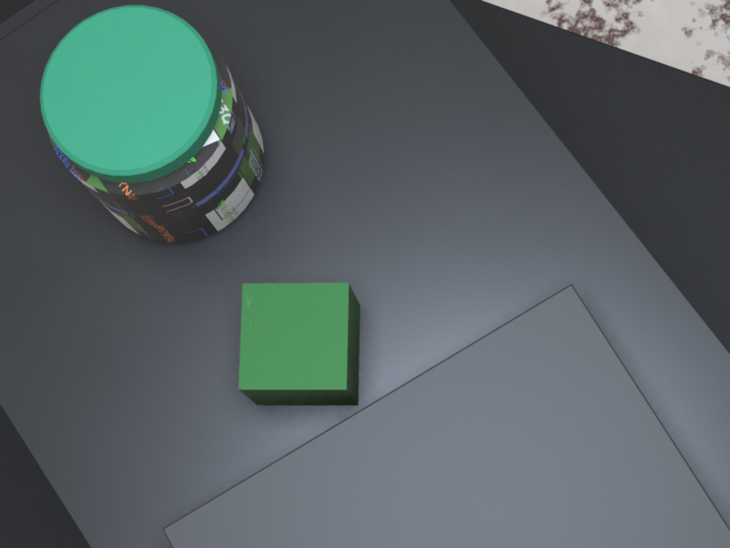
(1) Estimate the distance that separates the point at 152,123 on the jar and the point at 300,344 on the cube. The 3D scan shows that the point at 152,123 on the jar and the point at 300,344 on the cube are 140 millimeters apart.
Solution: 140 millimeters
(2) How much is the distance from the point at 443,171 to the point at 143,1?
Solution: 215 millimeters
